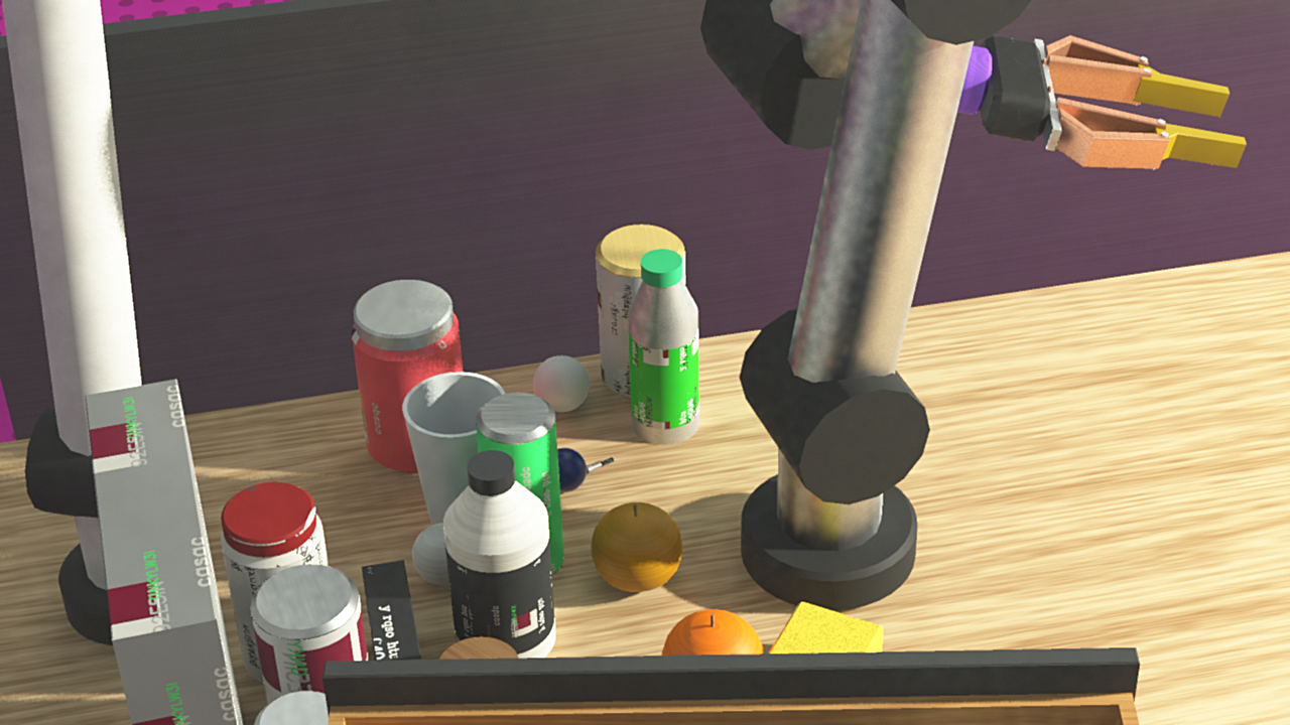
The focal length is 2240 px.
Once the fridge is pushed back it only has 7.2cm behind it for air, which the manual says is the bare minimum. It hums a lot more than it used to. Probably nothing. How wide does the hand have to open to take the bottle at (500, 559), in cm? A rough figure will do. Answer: 7cm, roughly.
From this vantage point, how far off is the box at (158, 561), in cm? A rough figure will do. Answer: It's about 118cm away.
